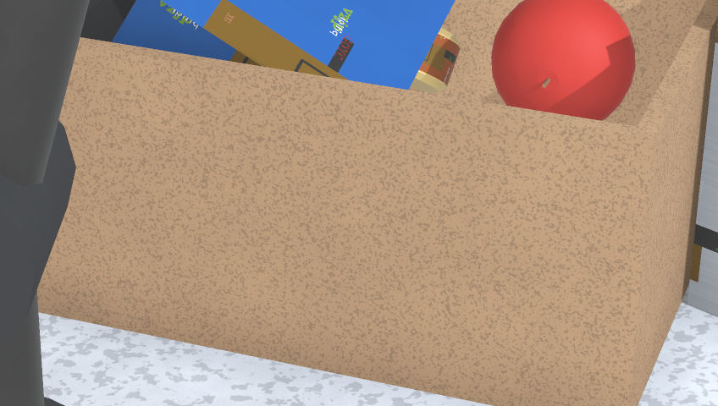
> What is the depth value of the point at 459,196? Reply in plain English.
About 1018 millimetres from the camera.
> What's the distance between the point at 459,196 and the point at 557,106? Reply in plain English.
I get 158 millimetres.
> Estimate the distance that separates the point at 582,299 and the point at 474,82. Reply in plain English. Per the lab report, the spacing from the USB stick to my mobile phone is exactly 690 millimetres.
Estimated: 323 millimetres.
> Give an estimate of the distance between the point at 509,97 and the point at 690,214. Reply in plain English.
The distance is about 125 millimetres.
